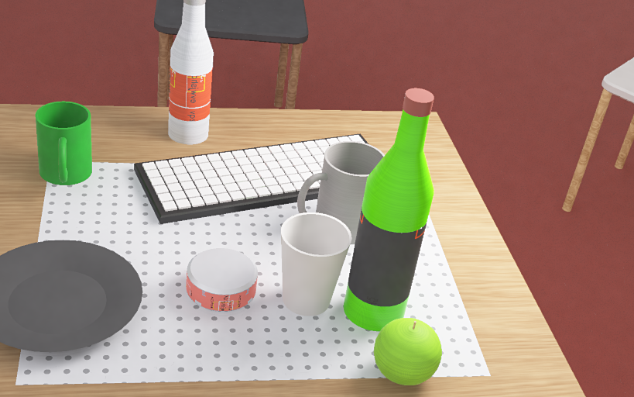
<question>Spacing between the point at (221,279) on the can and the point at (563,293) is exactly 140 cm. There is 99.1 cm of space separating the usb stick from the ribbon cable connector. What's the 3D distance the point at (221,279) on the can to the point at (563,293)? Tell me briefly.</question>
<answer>140 cm</answer>
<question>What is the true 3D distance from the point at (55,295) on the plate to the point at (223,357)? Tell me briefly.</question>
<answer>I get 17.5 cm.</answer>
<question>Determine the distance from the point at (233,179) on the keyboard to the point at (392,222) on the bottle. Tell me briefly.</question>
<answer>It comes to 28.7 cm.</answer>
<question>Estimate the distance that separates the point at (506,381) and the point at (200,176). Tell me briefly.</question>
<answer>It comes to 41.4 cm.</answer>
